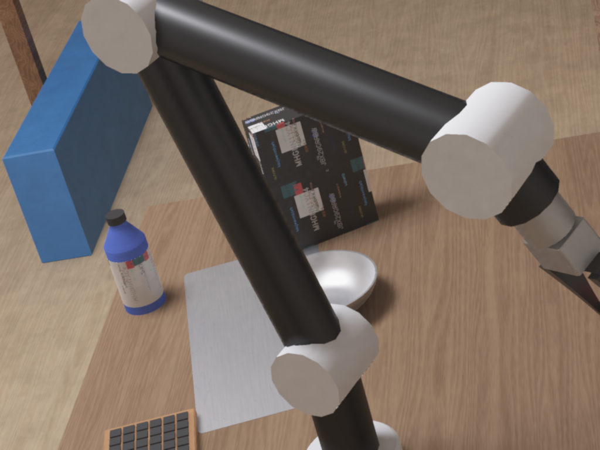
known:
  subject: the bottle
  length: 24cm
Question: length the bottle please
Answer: 24cm

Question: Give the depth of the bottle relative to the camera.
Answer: 327cm

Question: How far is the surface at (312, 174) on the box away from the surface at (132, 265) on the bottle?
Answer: 43cm

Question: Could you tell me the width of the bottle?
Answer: 9cm

